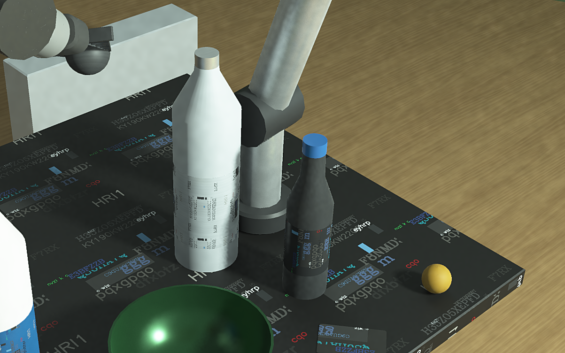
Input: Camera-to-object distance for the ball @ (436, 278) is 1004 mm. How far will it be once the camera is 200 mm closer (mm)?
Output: 804
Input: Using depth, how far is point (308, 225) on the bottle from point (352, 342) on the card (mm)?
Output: 121
